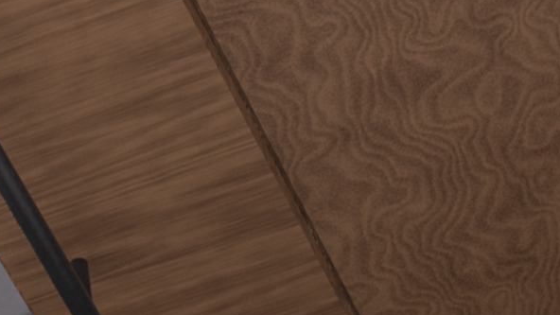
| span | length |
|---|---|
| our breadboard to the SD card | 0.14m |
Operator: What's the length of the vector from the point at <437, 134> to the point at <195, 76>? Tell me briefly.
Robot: Straight line: 0.14m.
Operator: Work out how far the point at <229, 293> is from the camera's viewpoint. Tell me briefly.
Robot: About 1.94m from the camera.
